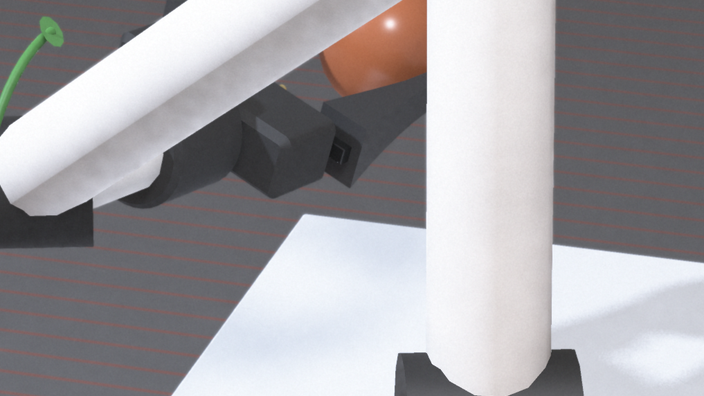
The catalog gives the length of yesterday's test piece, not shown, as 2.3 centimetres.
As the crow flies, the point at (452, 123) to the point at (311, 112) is 37 centimetres.
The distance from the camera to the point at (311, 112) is 156.2 centimetres.
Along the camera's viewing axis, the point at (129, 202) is 154.2 centimetres out.
